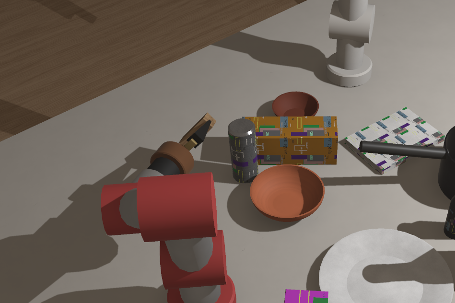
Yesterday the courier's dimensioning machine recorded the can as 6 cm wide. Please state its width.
6 cm.
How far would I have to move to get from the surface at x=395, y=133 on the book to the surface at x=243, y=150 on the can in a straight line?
Around 42 cm.
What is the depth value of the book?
Around 161 cm.
